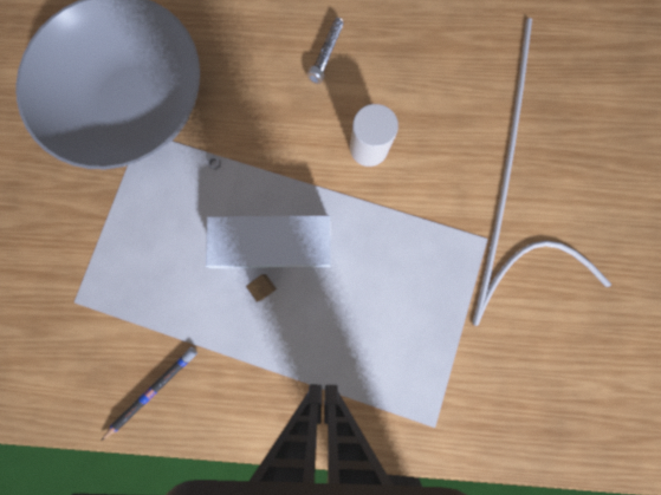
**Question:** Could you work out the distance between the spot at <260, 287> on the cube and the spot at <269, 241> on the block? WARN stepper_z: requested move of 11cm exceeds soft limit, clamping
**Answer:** about 5cm

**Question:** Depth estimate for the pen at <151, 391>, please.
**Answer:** about 29.1cm

